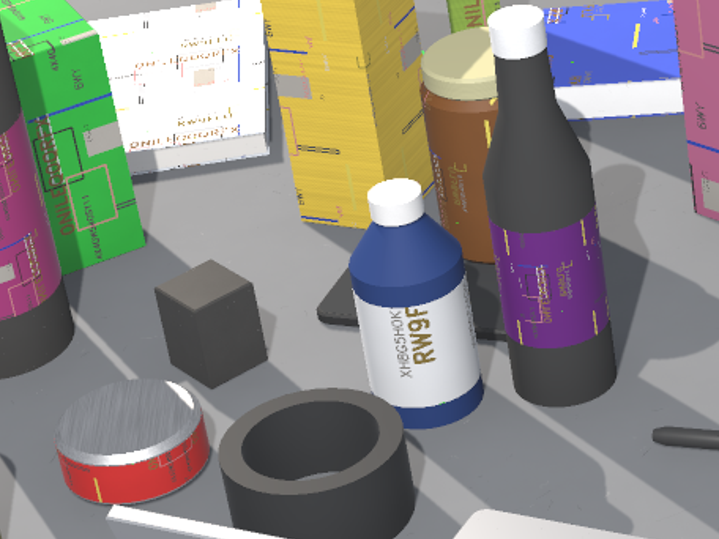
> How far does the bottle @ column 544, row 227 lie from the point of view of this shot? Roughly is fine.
1.6 m
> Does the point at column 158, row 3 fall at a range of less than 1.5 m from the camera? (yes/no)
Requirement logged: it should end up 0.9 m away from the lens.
No
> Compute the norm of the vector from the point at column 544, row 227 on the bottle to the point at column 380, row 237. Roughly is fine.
0.1 m
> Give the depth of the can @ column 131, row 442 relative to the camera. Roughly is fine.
1.6 m
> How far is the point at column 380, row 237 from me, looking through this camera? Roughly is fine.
1.6 m
